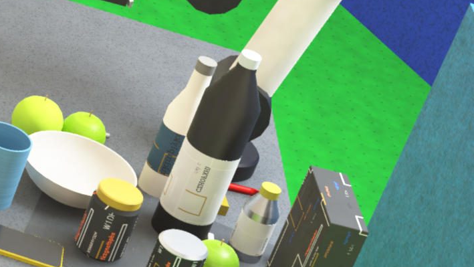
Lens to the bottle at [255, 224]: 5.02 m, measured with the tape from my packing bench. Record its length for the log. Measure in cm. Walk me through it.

Distance from the camera ≈ 502.0 cm, as given
Edges: (240, 260), (273, 183)
Apparent span = √((273 − 240)² + (260 − 183)²) = 84 px
Focal length ≈ 2390 px
True span = distance from the camera × apparent span ÷ focal length = 502.0 × 84 ÷ 2390 = 17.6 cm
